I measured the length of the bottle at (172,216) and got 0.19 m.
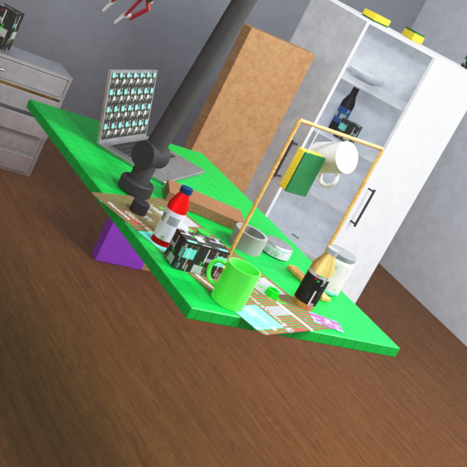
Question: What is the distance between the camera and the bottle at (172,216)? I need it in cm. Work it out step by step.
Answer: True span = 19.0 cm, as given
Endpoints: (159, 245), (188, 186)
Span in the image = sqrt((188 - 159)^2 + (245 - 186)^2) = 66 px
Focal length ≈ 970 px
Distance from the camera = focal length * true span / span in the image = 970 * 19.0 / 66 = 279.2 cm
